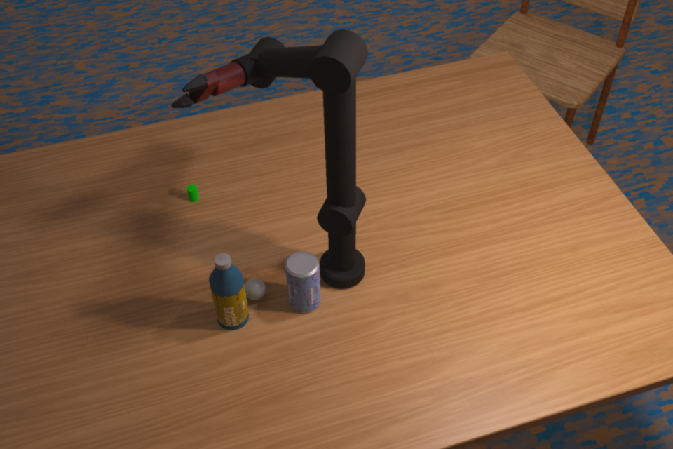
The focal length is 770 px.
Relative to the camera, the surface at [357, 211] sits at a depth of 1.46 m.
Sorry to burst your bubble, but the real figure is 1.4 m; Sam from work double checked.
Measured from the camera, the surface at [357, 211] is 1.4 m away.
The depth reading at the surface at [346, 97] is 1.2 m.
